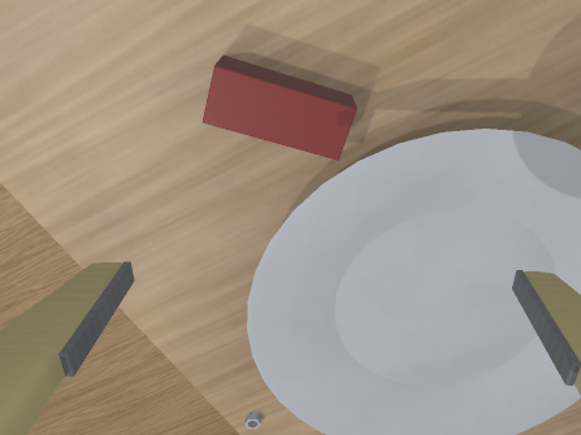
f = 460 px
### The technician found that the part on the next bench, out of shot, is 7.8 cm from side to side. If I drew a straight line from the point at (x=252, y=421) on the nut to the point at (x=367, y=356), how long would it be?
9.8 cm.

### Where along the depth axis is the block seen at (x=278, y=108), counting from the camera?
19.5 cm.

